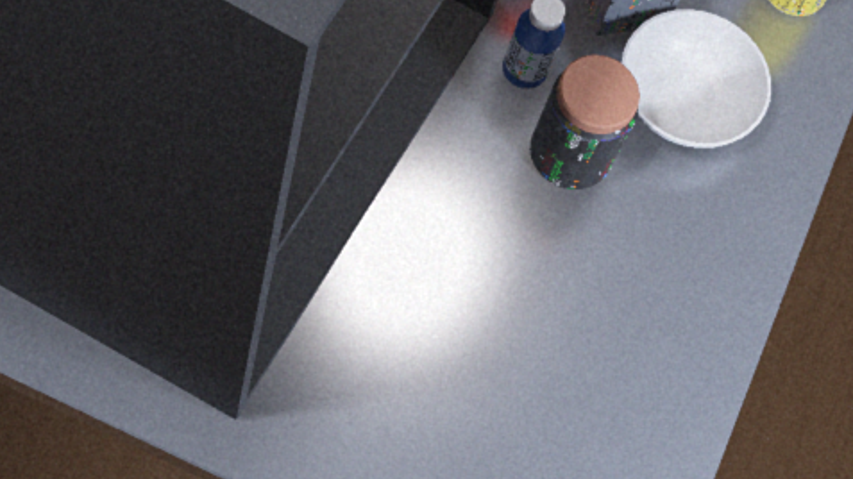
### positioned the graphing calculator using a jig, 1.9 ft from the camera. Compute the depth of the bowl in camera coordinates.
6.2 ft.

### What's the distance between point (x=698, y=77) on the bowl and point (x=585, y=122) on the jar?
0.7 ft.

